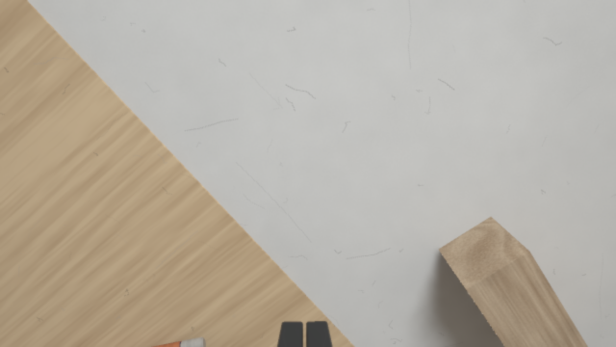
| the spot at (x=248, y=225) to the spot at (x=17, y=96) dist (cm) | 12.8 |
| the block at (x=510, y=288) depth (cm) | 21.2 |
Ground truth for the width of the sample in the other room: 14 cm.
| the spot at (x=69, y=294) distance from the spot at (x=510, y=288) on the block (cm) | 22.9 |
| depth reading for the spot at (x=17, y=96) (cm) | 21.8 |
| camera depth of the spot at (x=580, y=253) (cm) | 25.5 |
